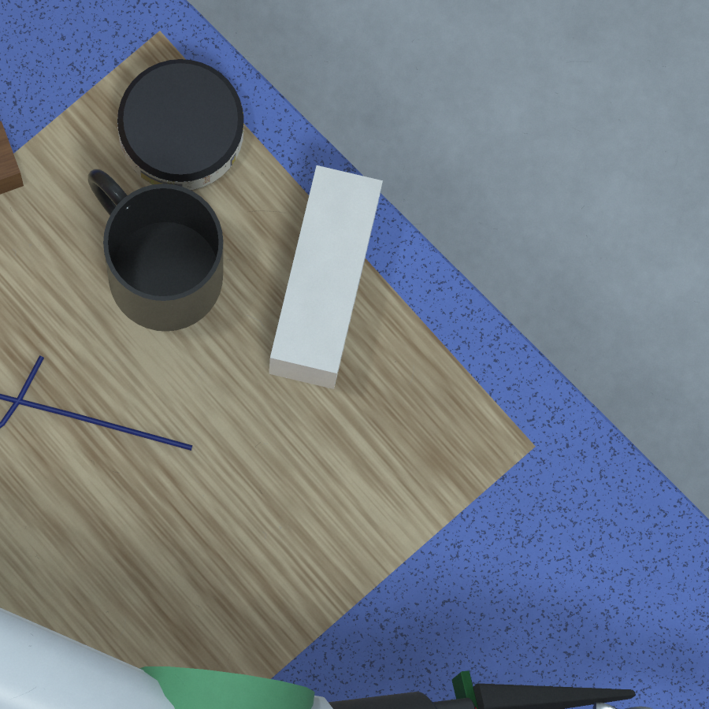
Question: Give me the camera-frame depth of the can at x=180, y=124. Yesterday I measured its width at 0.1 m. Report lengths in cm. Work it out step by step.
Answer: Real size ≈ 10.0 cm (from the question)
Opposite edges: (118, 114), (243, 132)
Size in pixels = √((243 − 118)² + (132 − 114)²) = 126 px
Focal length ≈ 3400 px
Distance = focal length × real size / size in pixels = 3400 × 10.0 / 126 = 269.8 cm
